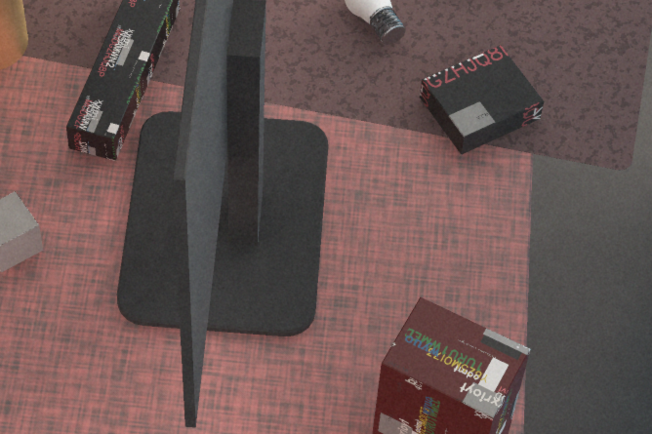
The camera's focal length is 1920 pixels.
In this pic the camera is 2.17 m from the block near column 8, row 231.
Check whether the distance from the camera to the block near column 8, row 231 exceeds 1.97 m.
yes
